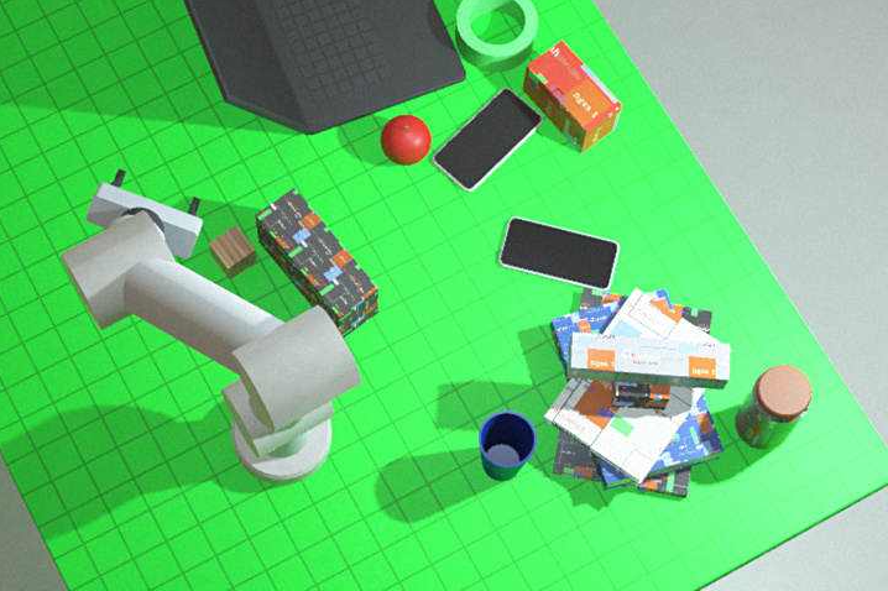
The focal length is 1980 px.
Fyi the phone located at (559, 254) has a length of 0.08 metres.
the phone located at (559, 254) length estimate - 0.08 metres
